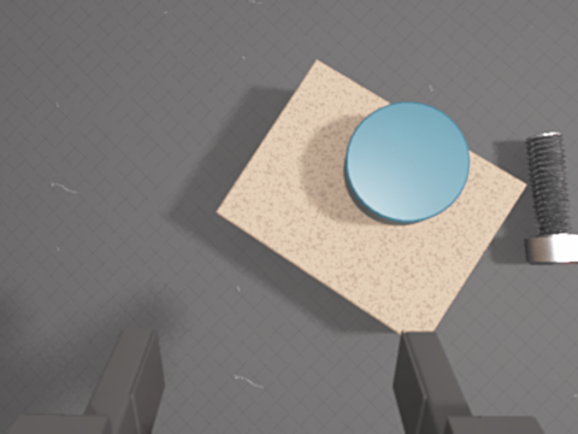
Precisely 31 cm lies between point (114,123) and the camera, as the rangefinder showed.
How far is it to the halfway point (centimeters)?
15.5 cm.
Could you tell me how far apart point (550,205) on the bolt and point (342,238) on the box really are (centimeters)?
12.2 cm.
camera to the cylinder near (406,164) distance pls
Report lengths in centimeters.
21.5 cm.
